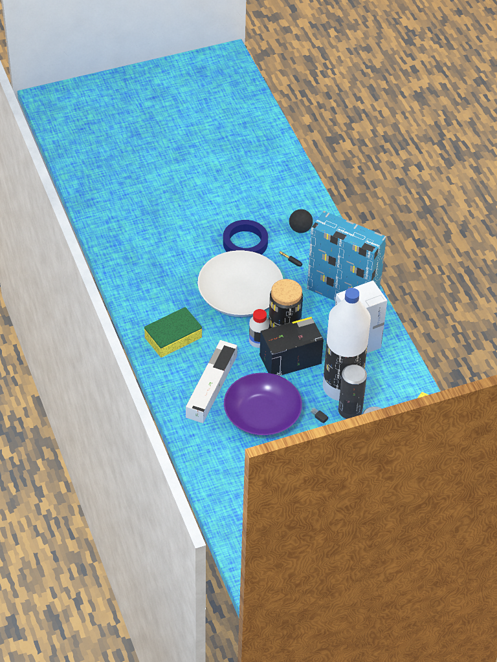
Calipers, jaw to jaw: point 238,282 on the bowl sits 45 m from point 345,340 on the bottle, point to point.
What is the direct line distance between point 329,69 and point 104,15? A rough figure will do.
roughly 147 cm
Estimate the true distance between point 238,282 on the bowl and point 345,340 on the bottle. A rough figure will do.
45 m can't be right. It looks like about 45 cm.
